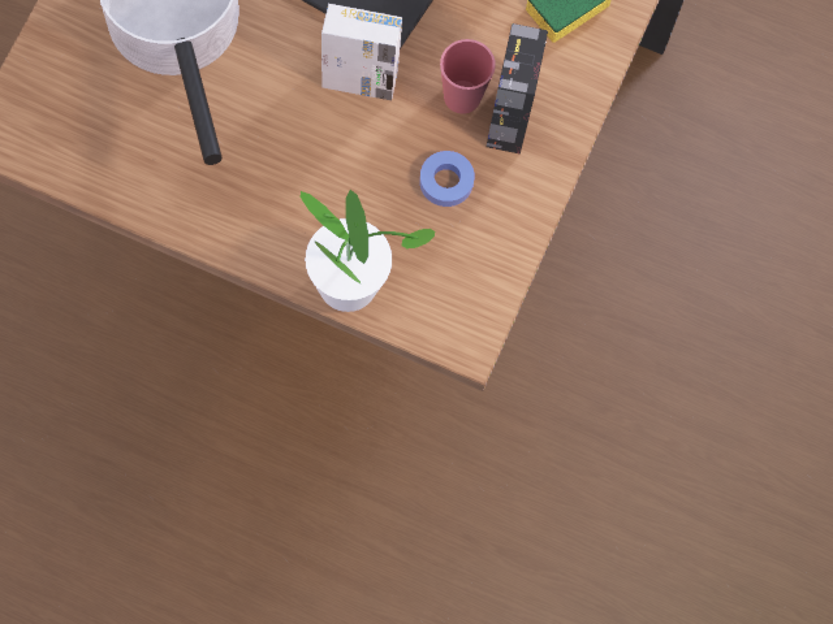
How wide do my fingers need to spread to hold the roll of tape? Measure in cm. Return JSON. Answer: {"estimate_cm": 6}
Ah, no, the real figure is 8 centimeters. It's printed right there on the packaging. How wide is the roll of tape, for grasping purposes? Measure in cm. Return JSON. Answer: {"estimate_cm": 8}
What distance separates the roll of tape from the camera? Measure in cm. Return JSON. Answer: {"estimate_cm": 305}
